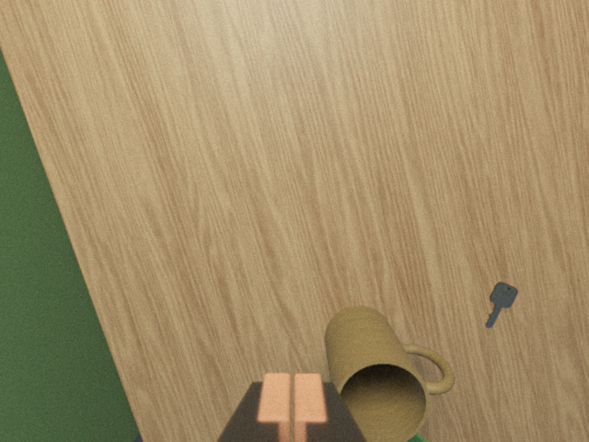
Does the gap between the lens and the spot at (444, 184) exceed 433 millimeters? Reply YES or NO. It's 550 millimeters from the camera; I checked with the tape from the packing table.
YES
